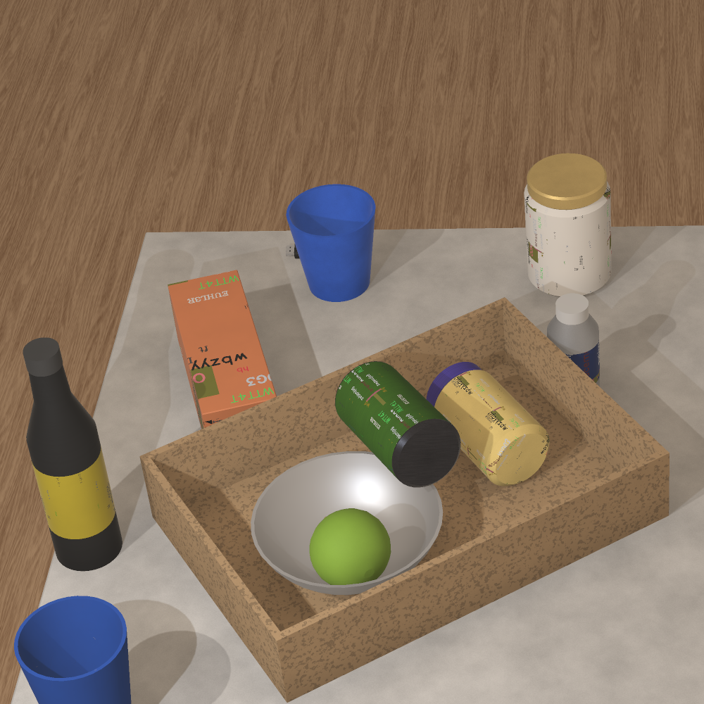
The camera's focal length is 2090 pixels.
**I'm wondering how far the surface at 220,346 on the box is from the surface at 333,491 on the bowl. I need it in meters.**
0.19

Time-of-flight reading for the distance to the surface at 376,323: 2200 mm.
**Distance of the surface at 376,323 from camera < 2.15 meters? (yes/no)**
no

